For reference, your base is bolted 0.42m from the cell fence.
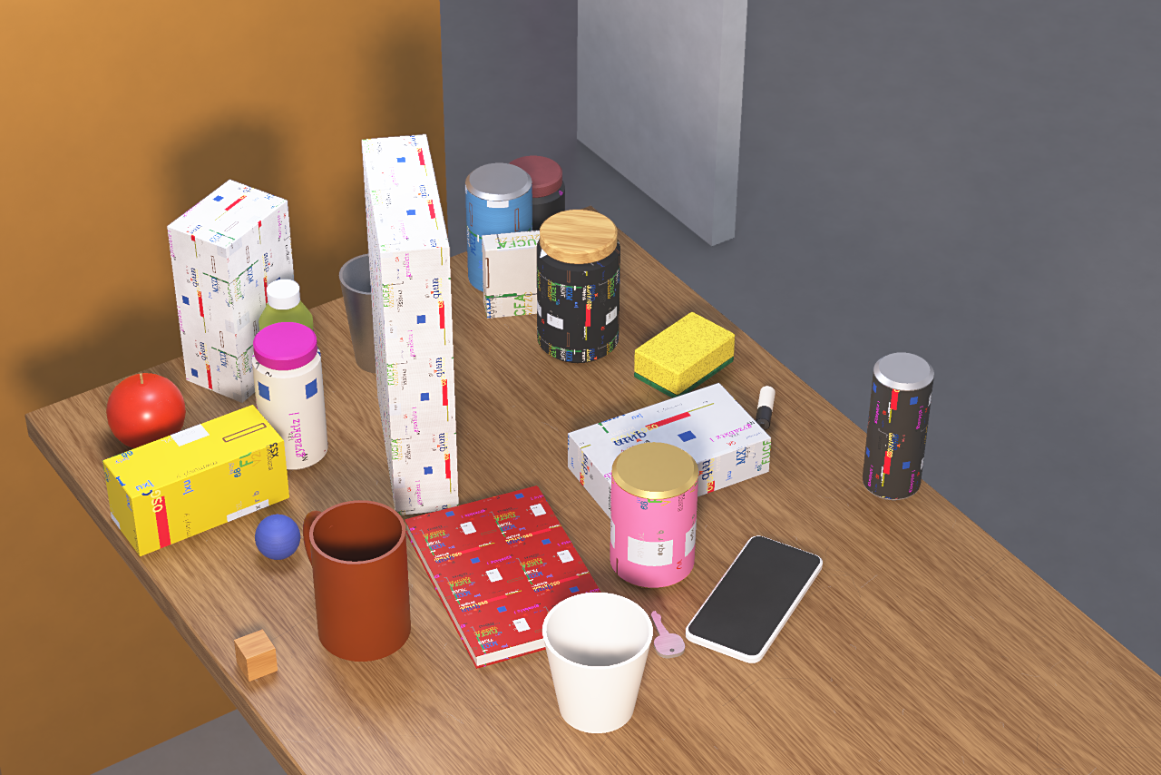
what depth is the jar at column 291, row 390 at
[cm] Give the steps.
Real size ≈ 13.9 cm
Opposite edges: (283, 322), (295, 469)
Size in pixels = √((295 - 283)² + (469 - 322)²) = 147 px
Focal length ≈ 2340 px
Depth = focal length × real size / size in pixels = 2340 × 13.9 / 147 = 221.3 cm
